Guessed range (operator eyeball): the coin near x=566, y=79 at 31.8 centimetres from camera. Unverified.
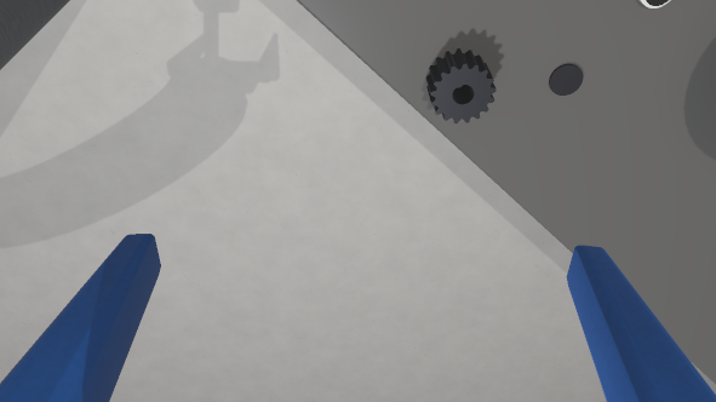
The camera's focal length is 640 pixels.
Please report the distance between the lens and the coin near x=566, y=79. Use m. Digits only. 0.417
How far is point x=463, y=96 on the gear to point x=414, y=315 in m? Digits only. 1.388
